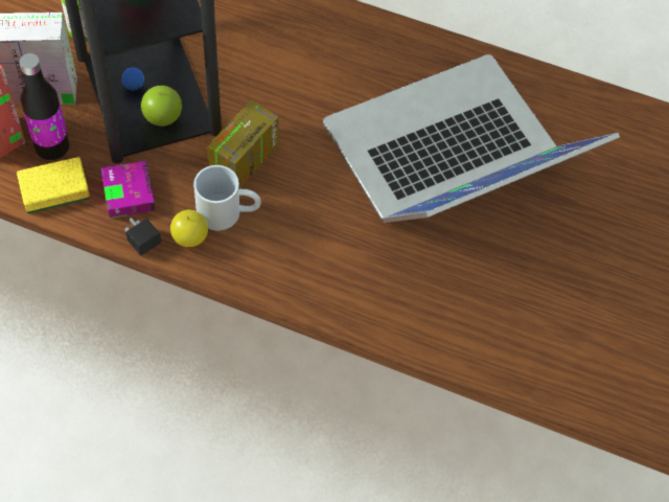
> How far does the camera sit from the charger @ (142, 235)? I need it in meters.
about 1.97 m
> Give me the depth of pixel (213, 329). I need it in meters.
about 2.62 m
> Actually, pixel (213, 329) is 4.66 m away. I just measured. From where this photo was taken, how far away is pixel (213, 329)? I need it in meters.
4.66 m
